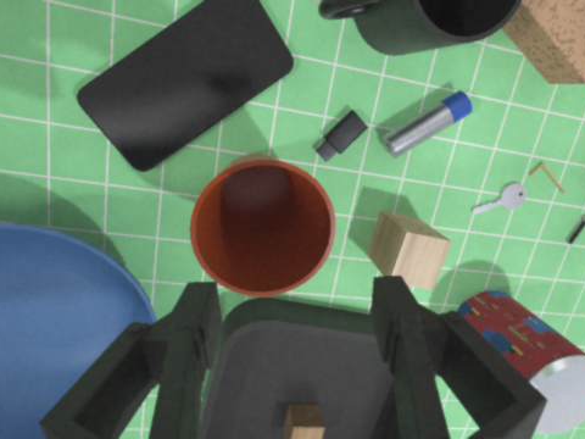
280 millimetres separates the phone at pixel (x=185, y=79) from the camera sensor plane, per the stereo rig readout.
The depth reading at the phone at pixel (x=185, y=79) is 280 millimetres.
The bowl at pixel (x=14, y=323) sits 324 millimetres from the camera.
